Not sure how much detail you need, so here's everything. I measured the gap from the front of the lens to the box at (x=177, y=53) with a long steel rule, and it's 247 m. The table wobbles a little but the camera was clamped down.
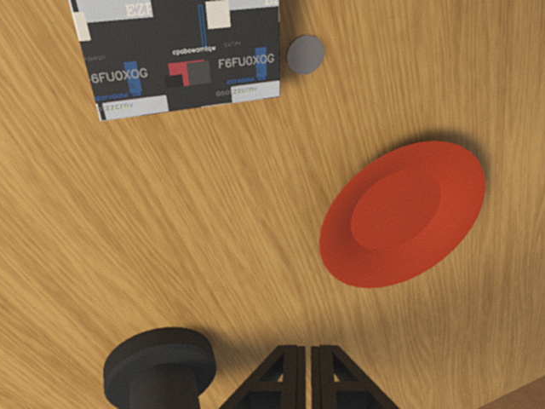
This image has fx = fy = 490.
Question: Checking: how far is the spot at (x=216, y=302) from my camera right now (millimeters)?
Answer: 394 mm

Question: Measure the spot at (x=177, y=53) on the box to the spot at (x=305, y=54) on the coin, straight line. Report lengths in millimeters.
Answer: 80 mm

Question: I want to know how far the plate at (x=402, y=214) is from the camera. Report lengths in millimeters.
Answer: 391 mm

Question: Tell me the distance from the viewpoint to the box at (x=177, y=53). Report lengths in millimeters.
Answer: That 247 m doesn't fit this picture. I'd estimate 247 mm.

